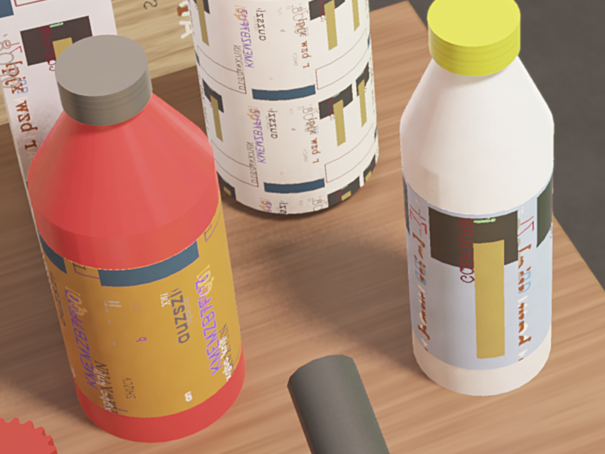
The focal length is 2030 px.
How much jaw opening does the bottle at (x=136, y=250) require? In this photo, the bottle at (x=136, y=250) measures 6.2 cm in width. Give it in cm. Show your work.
True span = 6.2 cm (given)
There's nothing to calculate: the width is 6.2 cm.
